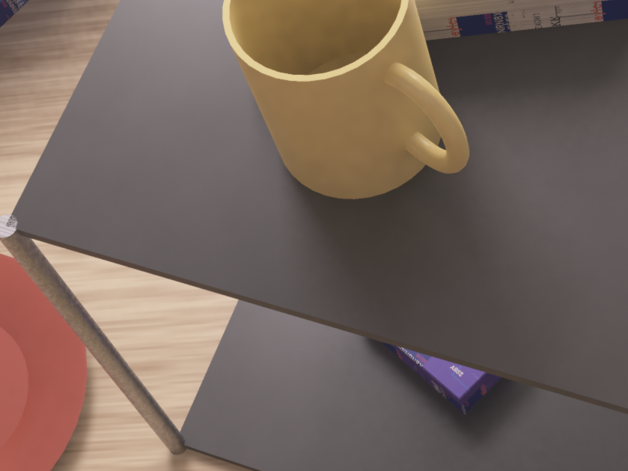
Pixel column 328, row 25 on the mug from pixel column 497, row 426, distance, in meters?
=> 0.346 metres
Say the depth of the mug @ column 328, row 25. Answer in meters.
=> 0.812 metres
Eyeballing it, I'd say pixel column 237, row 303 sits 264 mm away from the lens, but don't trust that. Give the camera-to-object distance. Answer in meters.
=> 1.136 metres
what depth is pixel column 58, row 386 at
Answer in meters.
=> 1.13 metres
